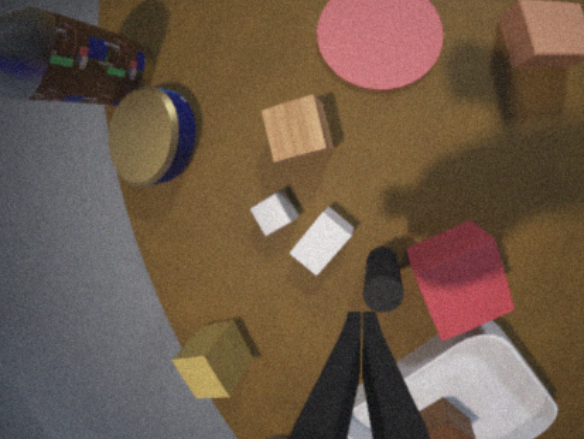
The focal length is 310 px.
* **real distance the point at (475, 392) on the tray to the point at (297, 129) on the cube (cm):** 29.6
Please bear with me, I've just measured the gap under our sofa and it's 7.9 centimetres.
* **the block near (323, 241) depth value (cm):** 22.2
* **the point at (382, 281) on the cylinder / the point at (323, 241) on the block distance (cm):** 5.8
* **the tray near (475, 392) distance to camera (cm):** 23.8
